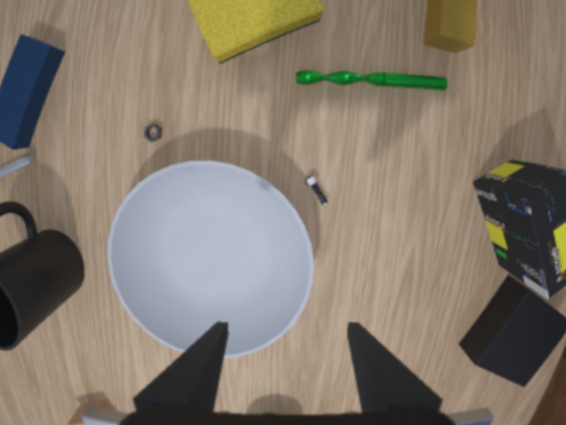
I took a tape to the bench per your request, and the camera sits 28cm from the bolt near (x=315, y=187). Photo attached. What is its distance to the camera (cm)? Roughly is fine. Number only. 28
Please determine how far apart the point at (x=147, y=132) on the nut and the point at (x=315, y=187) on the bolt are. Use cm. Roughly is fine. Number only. 14
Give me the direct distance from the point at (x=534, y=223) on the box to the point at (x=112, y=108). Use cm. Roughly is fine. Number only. 33
